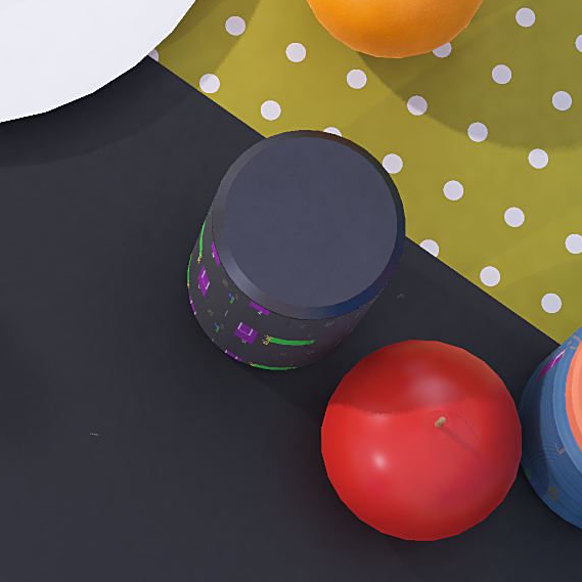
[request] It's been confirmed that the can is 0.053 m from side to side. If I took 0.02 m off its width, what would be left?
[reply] 0.033 m.
